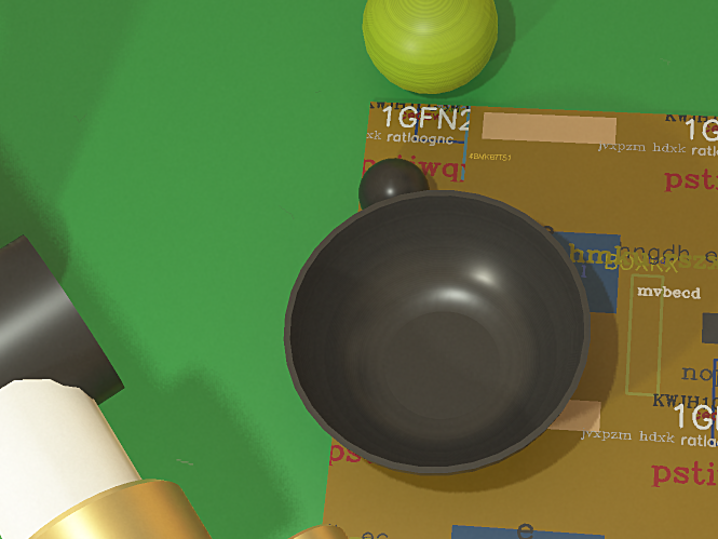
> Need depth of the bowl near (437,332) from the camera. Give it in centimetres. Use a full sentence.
The range from the camera to the bowl near (437,332) is 92.3 centimetres.
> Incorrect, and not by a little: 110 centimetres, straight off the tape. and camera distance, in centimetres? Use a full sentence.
The camera is separated from the bowl near (437,332) by 110 centimetres.
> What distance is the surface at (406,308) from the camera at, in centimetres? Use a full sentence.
The depth of the surface at (406,308) is 110.7 centimetres.
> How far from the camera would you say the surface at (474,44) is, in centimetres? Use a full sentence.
The distance from the camera to the surface at (474,44) is 112 centimetres.
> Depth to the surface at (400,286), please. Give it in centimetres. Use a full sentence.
The surface at (400,286) sits 110.7 centimetres from the camera.
